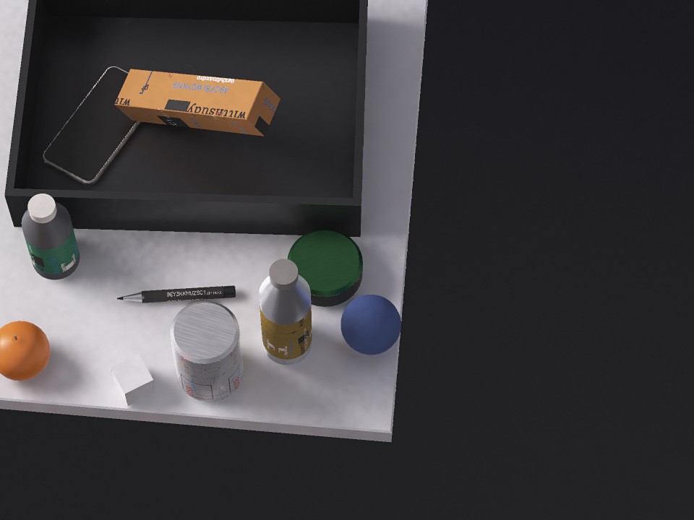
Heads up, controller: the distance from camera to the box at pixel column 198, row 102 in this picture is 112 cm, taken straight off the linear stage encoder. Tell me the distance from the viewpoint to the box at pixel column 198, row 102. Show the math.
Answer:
Depth = 112.0 cm (as stated)
There's nothing to calculate: the depth is 112.0 cm.
